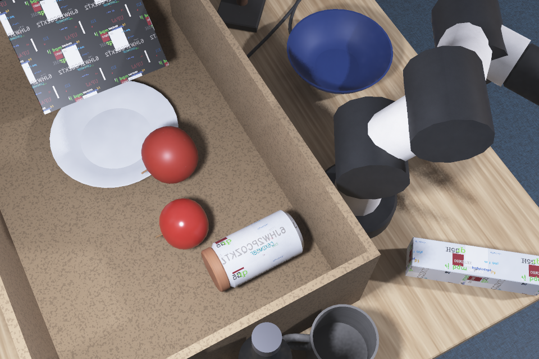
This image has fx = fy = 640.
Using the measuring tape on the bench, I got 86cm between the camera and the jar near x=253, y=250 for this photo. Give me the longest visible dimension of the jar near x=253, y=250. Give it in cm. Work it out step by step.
Distance = 86.0 cm (your figure)
Edge pixels: (208, 272), (298, 228)
Size in pixels = √((298 − 208)² + (272 − 228)²) = 100 px
Physical size = distance × size in pixels / focal length = 86.0 × 100 / 640 = 13.4 cm
